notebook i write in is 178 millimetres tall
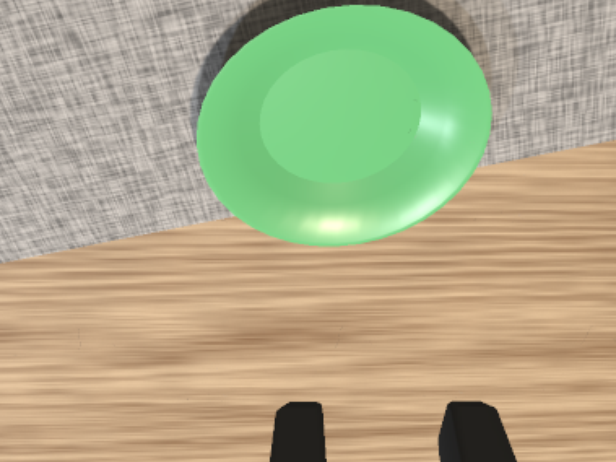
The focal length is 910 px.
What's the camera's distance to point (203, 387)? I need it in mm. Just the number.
680
